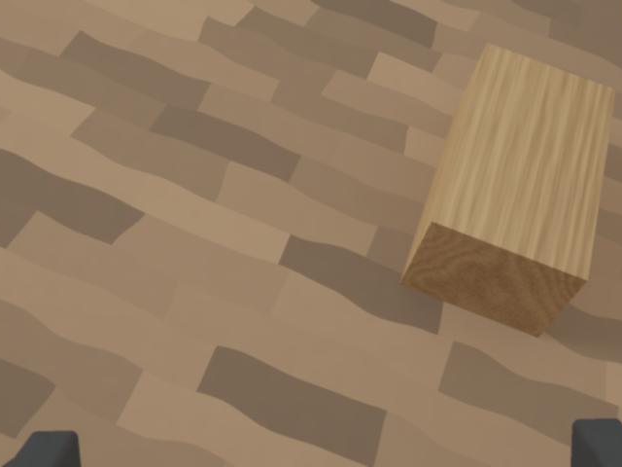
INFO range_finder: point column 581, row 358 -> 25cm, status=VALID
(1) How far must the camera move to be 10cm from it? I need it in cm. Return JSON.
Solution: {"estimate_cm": 15}
